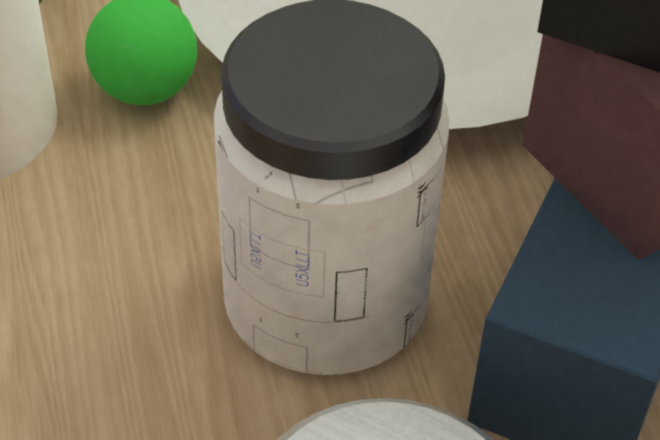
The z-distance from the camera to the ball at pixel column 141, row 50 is 50.9 centimetres.
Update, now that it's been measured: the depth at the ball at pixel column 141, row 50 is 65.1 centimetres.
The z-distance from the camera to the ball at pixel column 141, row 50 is 65.1 centimetres.
